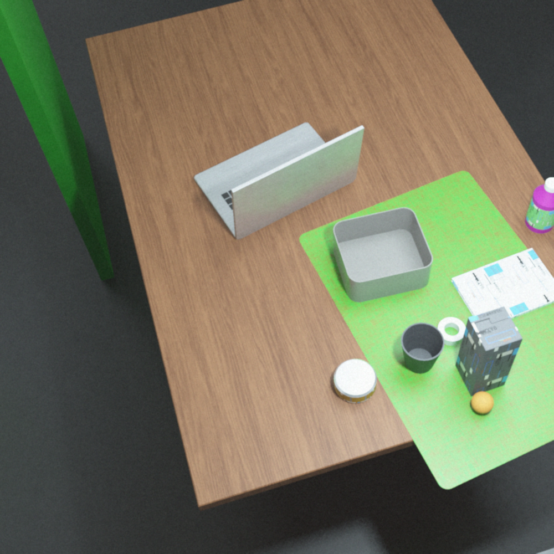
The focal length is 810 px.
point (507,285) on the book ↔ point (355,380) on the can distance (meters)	0.41
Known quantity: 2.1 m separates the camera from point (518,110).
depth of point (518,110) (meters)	2.1
